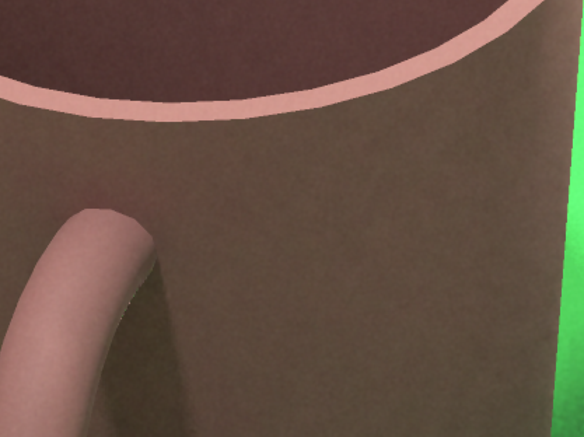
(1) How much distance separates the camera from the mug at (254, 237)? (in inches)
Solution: 7.3 inches
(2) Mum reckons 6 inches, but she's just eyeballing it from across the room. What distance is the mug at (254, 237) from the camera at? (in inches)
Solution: 7.3 inches
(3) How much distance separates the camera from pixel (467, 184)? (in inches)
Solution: 7.6 inches
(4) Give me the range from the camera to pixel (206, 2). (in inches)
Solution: 10.5 inches
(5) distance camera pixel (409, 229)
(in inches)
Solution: 7.5 inches
